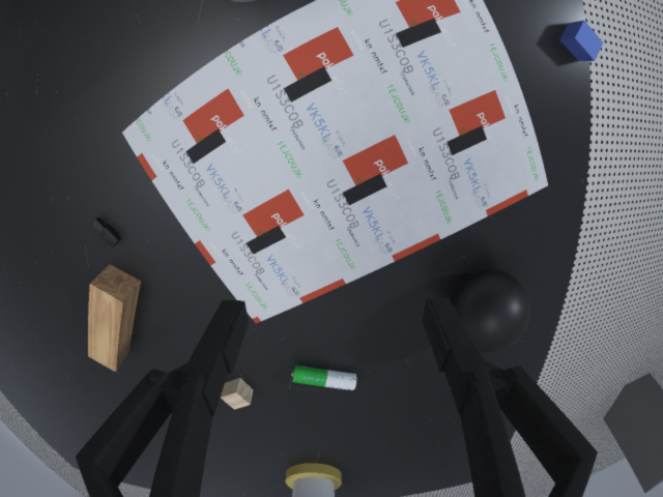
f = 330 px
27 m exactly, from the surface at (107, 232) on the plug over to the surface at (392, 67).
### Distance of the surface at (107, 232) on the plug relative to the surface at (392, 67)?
It looks closer to 27.2 cm, so I'd double-check that 27 m.

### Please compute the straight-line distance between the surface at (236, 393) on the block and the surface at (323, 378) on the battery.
9.6 cm

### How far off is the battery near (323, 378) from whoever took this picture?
31.4 cm

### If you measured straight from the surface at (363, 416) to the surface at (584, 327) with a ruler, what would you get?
170.4 cm

